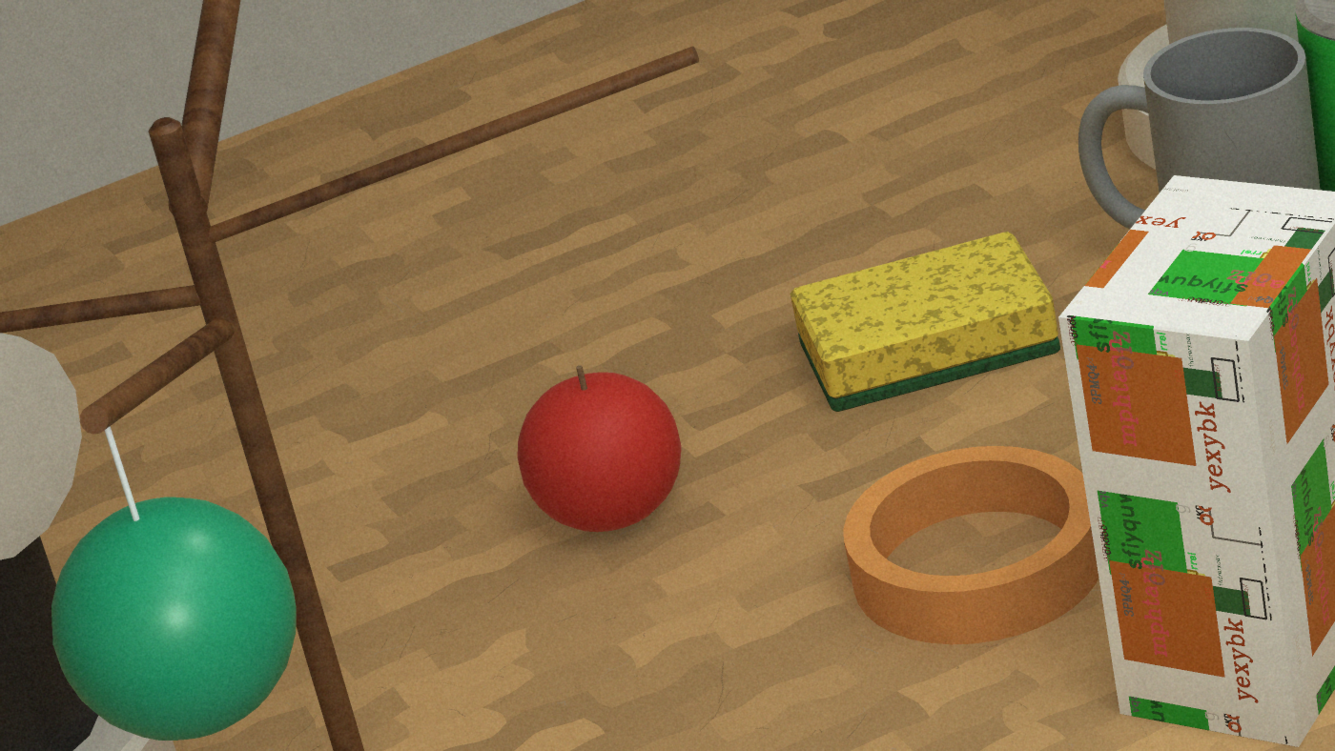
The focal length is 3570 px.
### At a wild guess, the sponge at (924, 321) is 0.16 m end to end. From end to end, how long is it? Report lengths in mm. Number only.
103

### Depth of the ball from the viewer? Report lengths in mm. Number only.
948

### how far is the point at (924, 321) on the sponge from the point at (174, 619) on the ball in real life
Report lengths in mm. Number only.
580

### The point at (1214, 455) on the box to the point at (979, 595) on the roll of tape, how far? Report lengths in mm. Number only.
154

